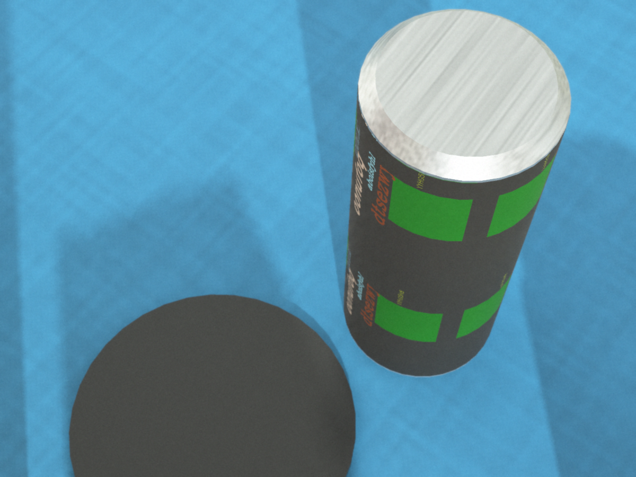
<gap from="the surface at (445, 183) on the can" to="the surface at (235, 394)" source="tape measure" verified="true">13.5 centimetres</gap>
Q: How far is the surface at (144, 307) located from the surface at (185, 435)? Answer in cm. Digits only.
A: 5.1
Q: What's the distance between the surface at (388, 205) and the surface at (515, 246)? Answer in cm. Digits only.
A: 4.4
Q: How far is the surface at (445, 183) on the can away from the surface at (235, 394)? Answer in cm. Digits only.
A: 13.5
